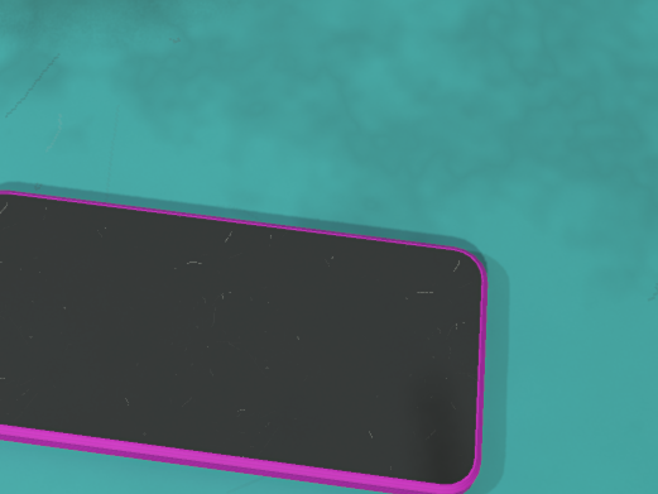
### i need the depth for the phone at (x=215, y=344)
356 mm

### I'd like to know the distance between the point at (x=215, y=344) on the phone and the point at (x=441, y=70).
114 mm

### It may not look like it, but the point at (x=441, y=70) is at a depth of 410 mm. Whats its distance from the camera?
410 mm

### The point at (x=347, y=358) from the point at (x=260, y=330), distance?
24 mm

